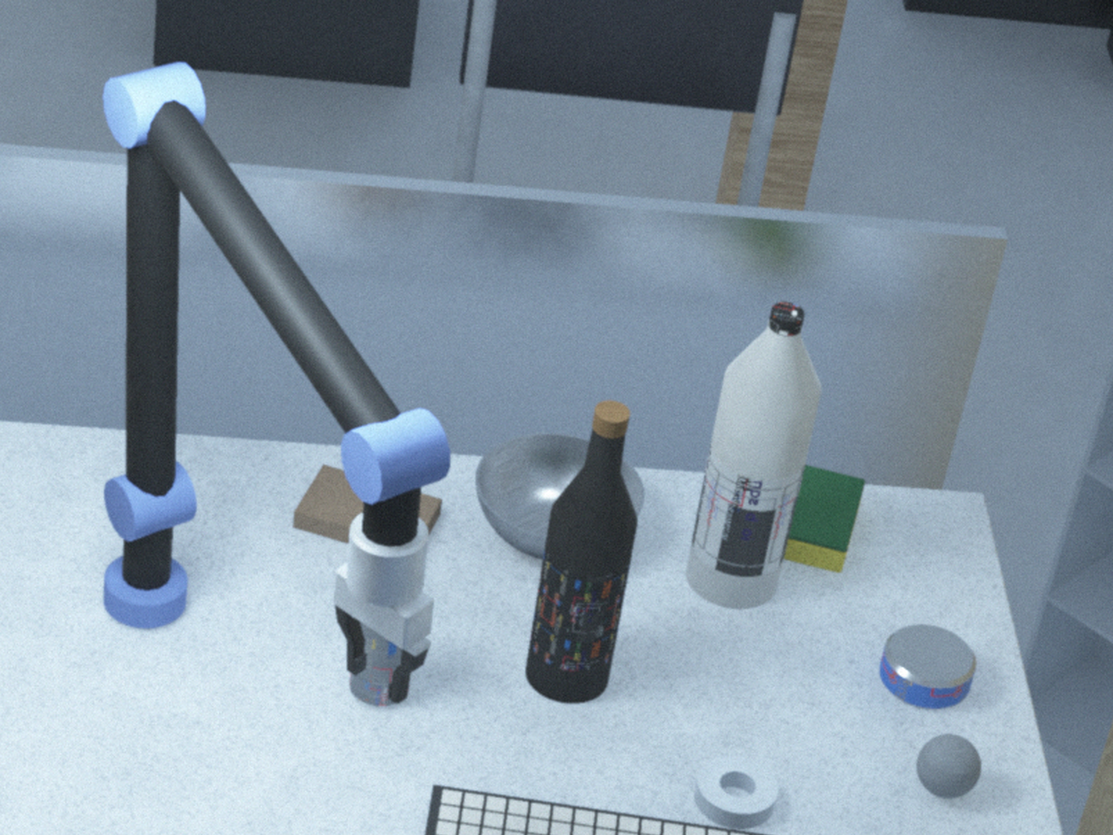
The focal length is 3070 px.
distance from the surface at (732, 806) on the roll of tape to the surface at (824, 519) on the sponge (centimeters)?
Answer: Looks like 40 cm.
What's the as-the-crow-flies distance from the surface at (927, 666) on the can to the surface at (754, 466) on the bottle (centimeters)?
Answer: It comes to 24 cm.
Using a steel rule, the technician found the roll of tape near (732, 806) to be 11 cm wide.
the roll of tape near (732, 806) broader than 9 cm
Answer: Yep.
